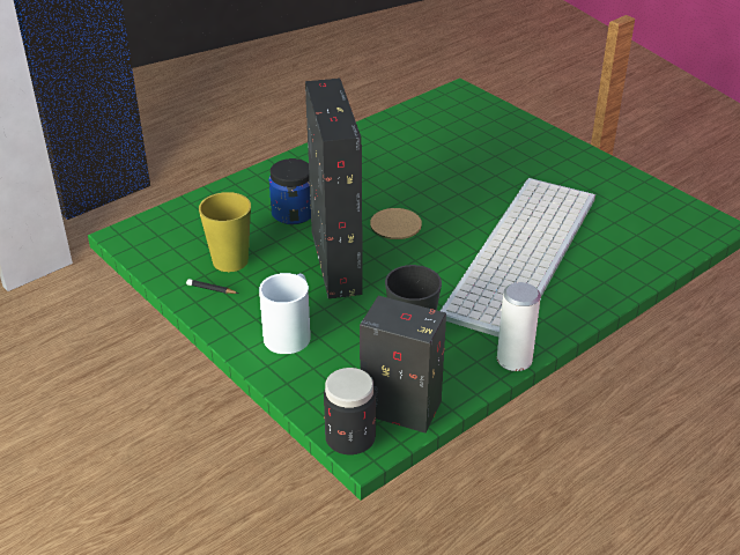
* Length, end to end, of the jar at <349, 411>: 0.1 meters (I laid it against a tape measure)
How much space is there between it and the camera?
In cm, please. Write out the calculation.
Actual size = 10.0 cm (as stated)
Opposite edges: (349, 368), (349, 453)
Size in the image = 453 - 368 = 85 px
Focal length ≈ 1040 px
Depth = focal length · actual size / size in the image = 1040 · 10.0 / 85 = 122.4 cm
